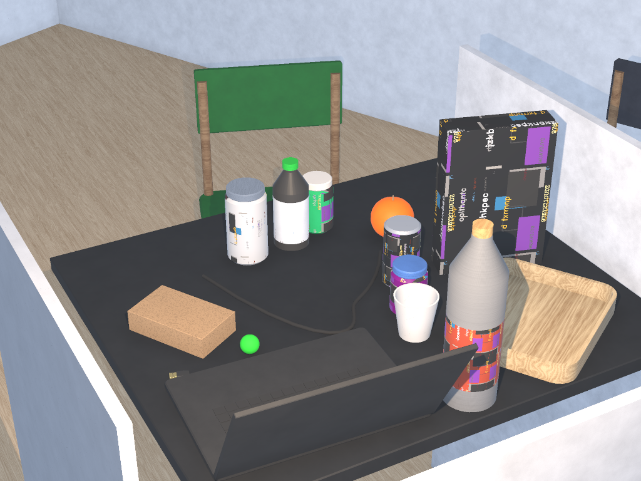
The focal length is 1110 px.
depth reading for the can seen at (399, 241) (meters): 1.95
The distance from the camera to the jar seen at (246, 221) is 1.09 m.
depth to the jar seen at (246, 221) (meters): 1.09
